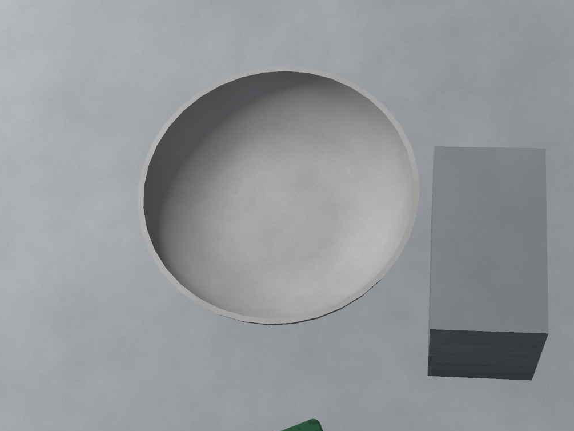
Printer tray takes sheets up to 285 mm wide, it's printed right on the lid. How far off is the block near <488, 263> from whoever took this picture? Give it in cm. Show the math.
Actual size: about 5.3 cm
Edge pixels: (430, 261), (546, 264)
Size in pixels = sqrt((546 - 430)^2 + (264 - 261)^2) = 116 px
Focal length: about 1180 px
Distance = focal length * actual size / size in pixels = 1180 * 5.3 / 116 = 53.9 cm
